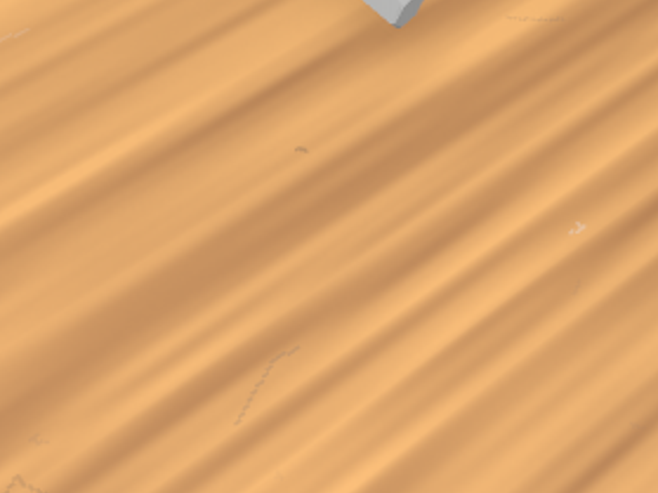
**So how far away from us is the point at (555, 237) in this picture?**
0.132 m.

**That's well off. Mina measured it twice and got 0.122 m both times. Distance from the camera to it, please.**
0.122 m.

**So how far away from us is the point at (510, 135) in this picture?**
0.127 m.

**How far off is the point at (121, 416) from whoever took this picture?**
0.114 m.

